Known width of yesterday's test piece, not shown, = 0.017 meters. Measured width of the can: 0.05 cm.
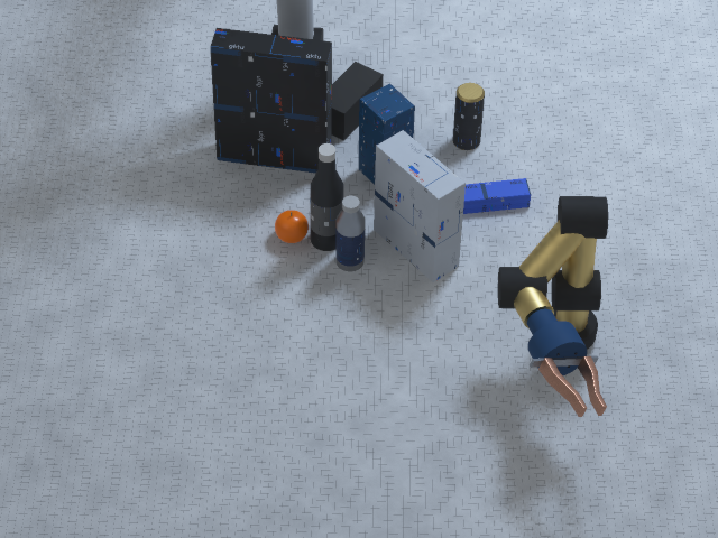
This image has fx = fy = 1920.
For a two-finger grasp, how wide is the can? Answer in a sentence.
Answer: Roughly 0.05 meters. The 0.05 cm figure must have the wrong number or unit.
